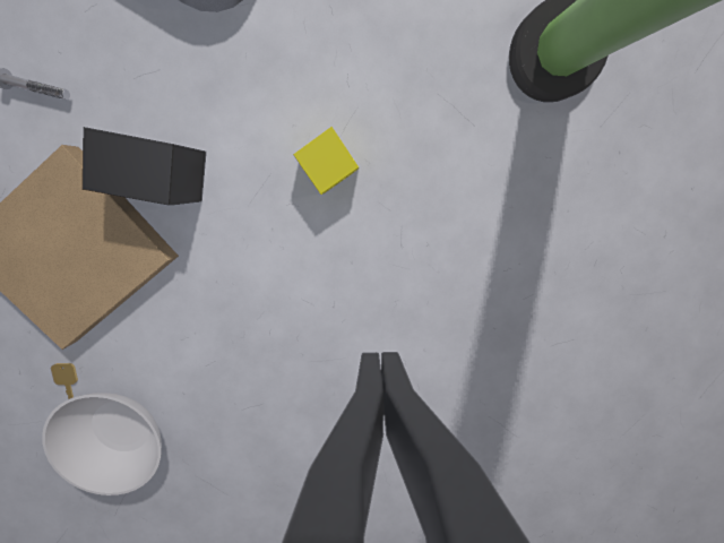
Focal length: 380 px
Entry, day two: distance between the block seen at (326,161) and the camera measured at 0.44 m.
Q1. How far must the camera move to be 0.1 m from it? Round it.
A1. Going by the figure you gave, it's 0.34 m.

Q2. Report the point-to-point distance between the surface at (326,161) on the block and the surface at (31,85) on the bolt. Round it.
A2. The 3D distance between the surface at (326,161) on the block and the surface at (31,85) on the bolt comes to 0.37 m.

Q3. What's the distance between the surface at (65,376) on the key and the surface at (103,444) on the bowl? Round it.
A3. A straight line from the surface at (65,376) on the key to the surface at (103,444) on the bowl would be 0.12 m long.

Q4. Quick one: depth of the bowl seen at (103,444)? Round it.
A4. The range from the camera to the bowl seen at (103,444) is 0.58 m.

